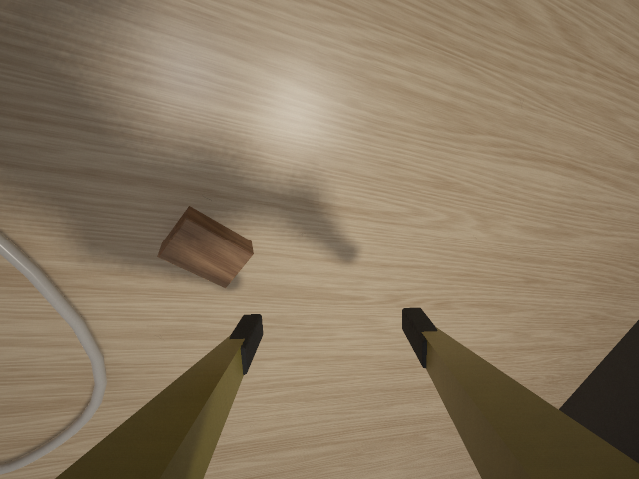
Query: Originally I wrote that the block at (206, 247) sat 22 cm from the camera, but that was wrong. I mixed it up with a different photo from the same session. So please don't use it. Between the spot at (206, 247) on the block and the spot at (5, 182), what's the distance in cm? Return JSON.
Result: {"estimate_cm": 8.7}
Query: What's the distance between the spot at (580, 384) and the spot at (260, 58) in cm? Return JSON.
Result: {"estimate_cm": 54.3}
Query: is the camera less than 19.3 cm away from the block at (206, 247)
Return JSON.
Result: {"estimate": true}
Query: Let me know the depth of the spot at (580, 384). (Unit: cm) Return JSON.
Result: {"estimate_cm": 41.5}
